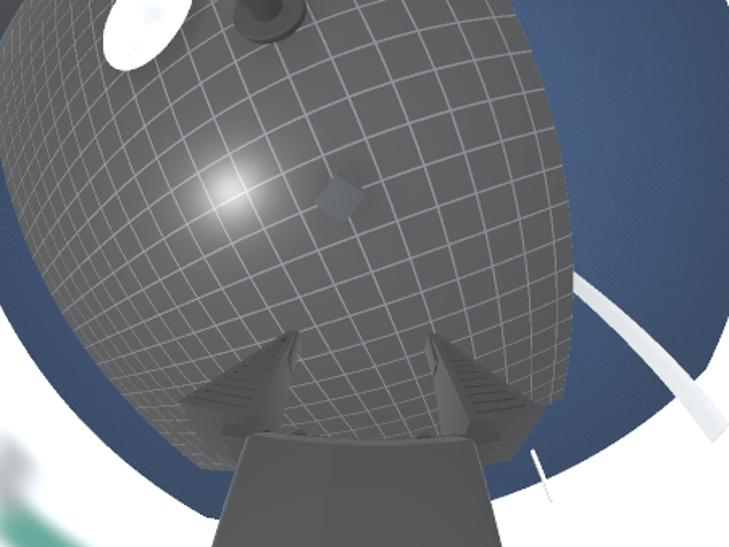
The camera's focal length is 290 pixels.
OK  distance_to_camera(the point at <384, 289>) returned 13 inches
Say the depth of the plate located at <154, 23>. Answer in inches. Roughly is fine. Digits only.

7

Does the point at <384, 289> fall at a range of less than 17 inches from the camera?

yes

